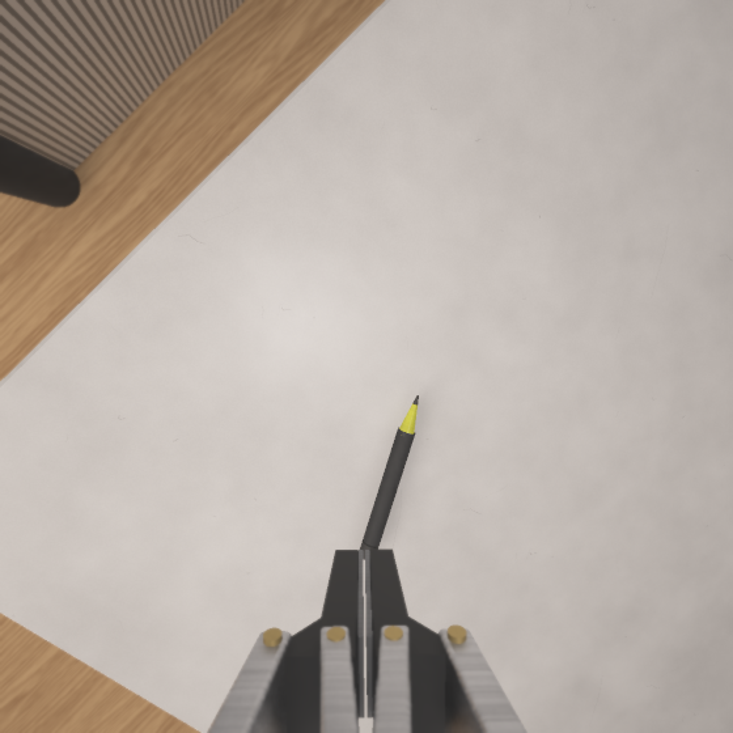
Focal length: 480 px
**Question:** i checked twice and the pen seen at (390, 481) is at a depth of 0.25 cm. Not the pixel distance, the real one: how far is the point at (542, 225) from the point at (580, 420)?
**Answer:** 0.11 m

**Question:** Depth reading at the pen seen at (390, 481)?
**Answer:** 0.25 cm can't be right. It looks like about 0.25 m.

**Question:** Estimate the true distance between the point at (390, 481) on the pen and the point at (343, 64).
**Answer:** 0.2 m

